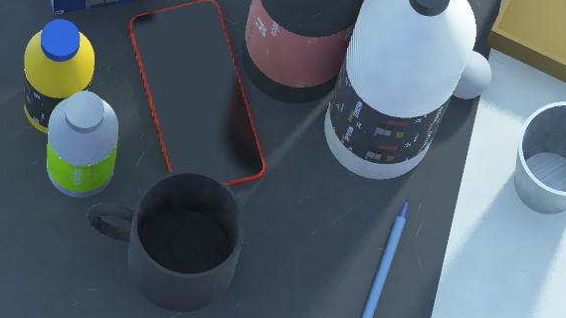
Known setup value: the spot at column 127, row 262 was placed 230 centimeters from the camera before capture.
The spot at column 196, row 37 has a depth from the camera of 236 centimeters.
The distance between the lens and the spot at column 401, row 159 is 230 centimeters.
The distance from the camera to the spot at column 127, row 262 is 230 centimeters.
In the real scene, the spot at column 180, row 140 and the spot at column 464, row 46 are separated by 32 centimeters, point to point.
